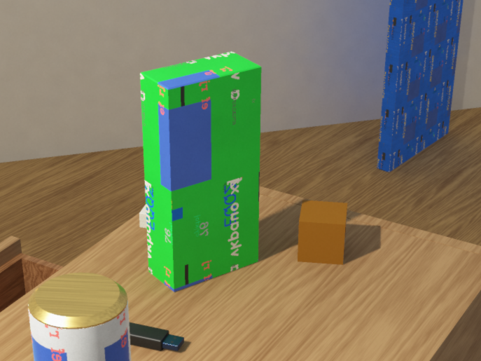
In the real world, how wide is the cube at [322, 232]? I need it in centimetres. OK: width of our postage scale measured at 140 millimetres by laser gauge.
~3.7 centimetres
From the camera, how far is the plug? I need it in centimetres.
~78.8 centimetres
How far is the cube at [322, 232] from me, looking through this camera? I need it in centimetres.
~89 centimetres
